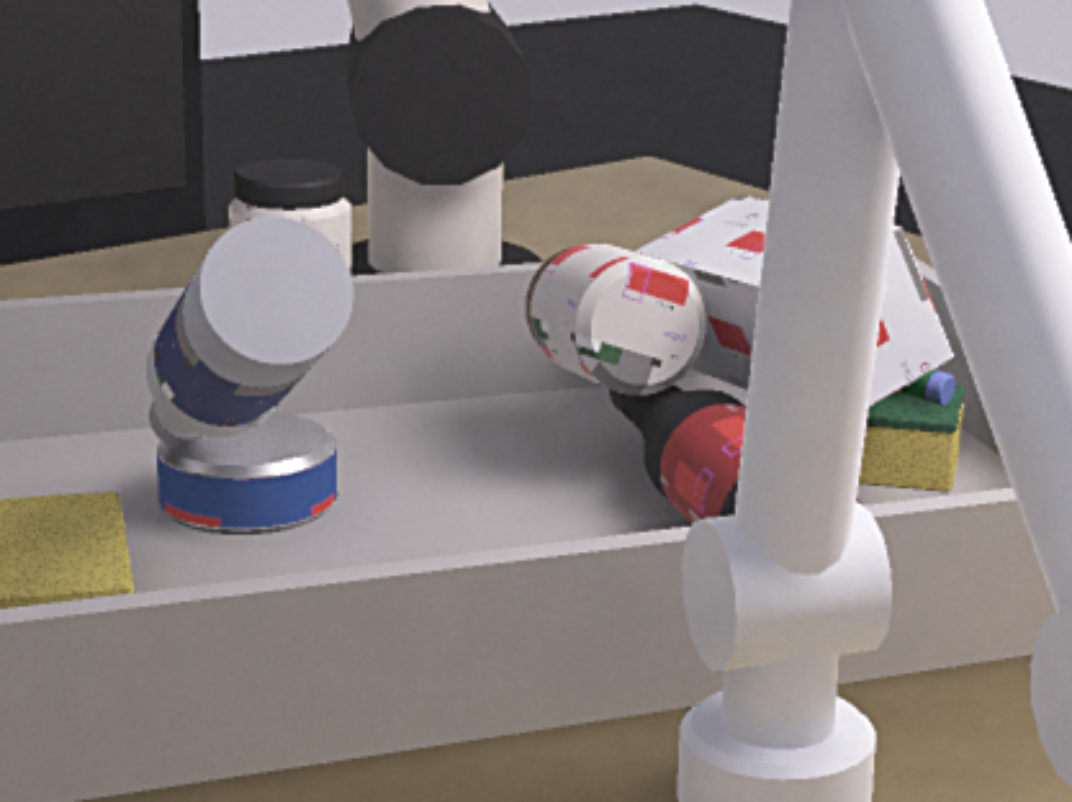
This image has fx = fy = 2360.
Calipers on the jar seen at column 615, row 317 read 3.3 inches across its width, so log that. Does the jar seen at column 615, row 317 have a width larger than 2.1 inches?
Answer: Yes.
